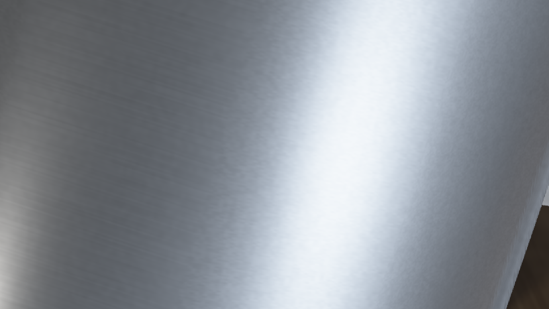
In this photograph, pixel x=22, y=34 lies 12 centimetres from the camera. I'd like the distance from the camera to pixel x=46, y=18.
11.9 centimetres
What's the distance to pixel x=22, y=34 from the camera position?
12 centimetres
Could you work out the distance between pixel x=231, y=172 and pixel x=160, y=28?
1.7 centimetres
